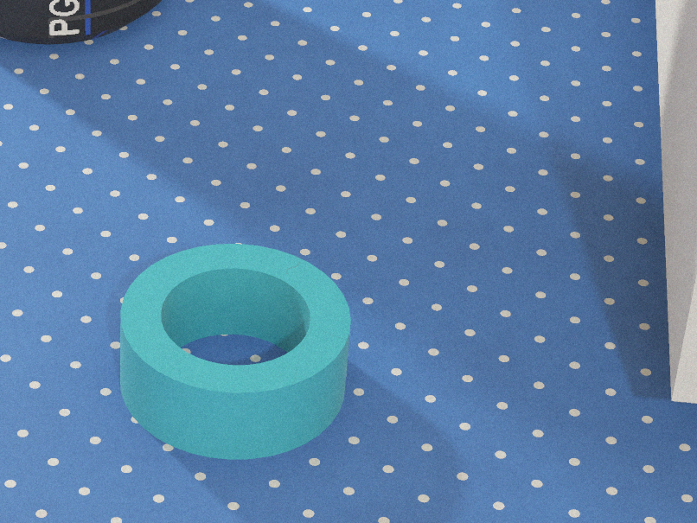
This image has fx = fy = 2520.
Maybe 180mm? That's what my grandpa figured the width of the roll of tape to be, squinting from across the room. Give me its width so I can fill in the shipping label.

Approx. 48mm.

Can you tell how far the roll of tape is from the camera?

Approx. 520mm.

